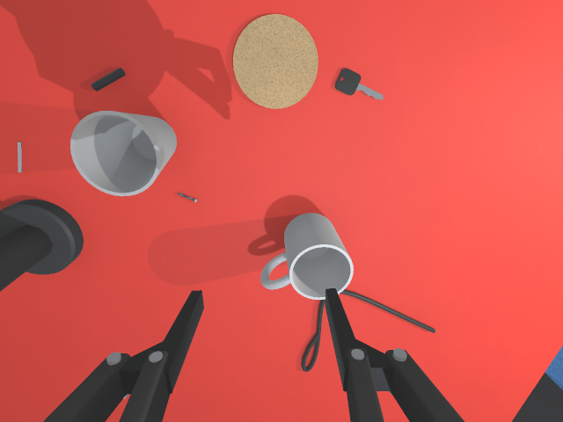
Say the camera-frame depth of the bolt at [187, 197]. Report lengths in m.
The bolt at [187, 197] is at a depth of 0.347 metres.
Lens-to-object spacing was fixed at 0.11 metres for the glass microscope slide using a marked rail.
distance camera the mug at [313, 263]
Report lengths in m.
The camera sees the mug at [313, 263] at a depth of 0.375 metres.
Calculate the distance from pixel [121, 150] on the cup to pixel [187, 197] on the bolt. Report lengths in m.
Taking depth into account, pixel [121, 150] on the cup and pixel [187, 197] on the bolt are 0.083 metres apart.
